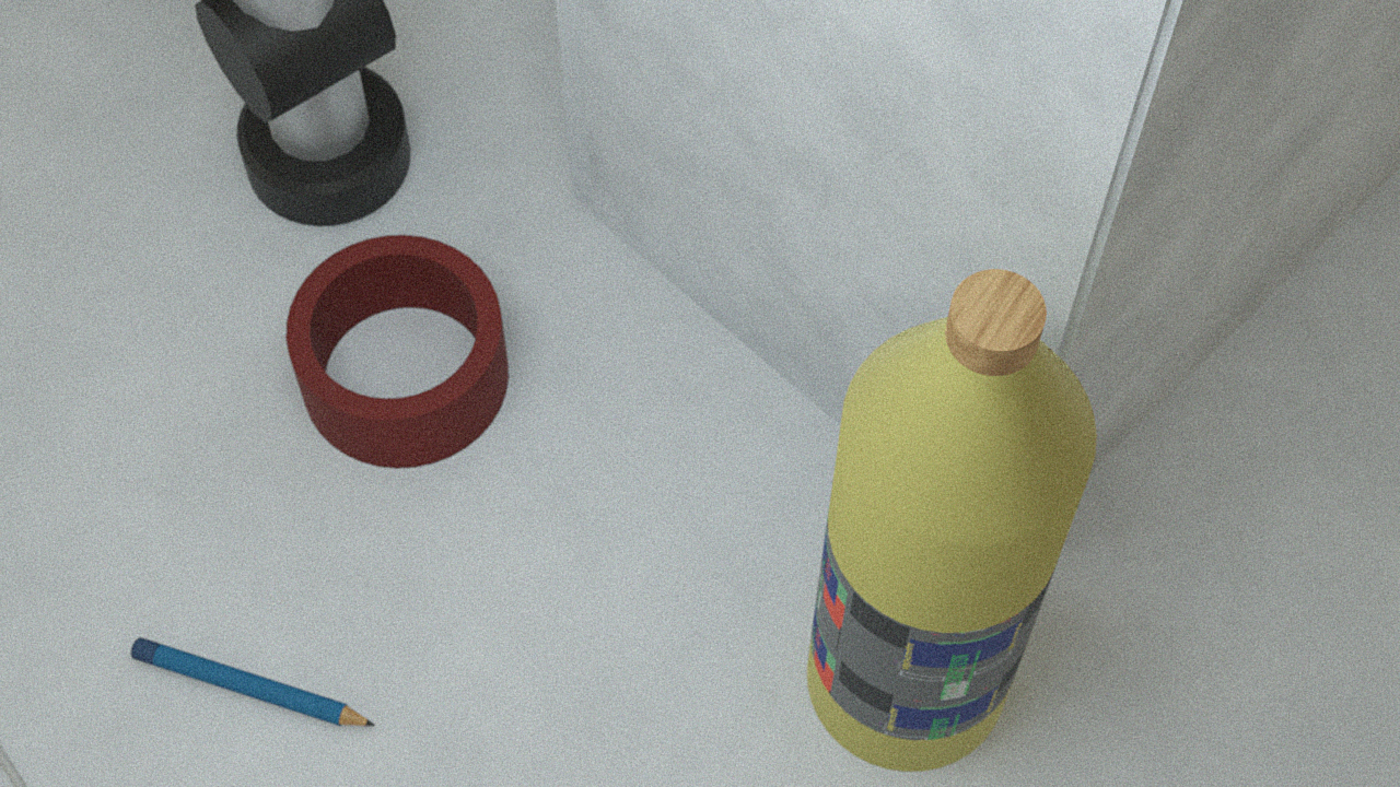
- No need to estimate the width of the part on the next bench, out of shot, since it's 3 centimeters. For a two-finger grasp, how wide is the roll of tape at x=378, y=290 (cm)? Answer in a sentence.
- For the roll of tape at x=378, y=290, the width is 9.5 cm.
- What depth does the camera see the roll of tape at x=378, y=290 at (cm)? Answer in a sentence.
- The z-distance from the camera to the roll of tape at x=378, y=290 is 101.1 cm.
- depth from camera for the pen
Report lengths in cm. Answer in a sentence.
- The range from the camera to the pen is 92.6 cm.
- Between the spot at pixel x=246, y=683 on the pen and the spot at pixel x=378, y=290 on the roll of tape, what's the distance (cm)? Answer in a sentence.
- The spot at pixel x=246, y=683 on the pen and the spot at pixel x=378, y=290 on the roll of tape are 19.9 cm apart.
